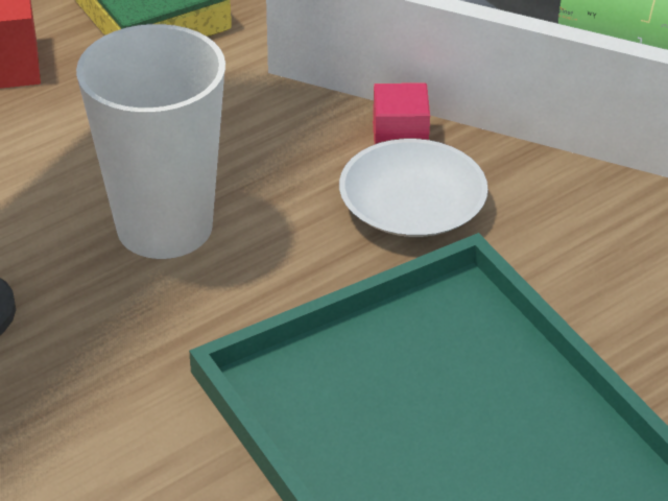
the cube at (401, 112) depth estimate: 89 cm
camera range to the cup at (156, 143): 78 cm
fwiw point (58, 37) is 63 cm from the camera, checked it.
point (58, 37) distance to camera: 63 cm
